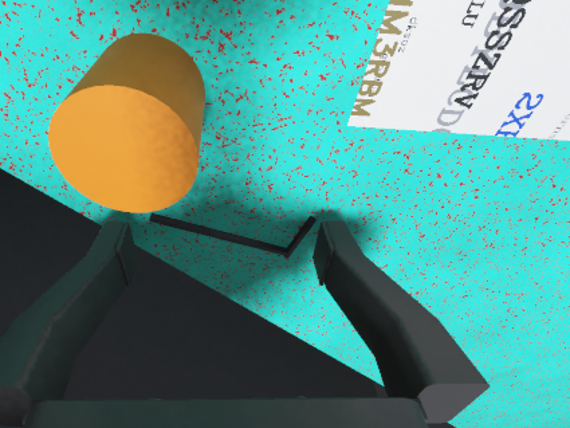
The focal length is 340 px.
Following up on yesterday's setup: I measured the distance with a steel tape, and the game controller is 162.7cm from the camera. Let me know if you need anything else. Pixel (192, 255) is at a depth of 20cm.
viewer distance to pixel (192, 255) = 20cm
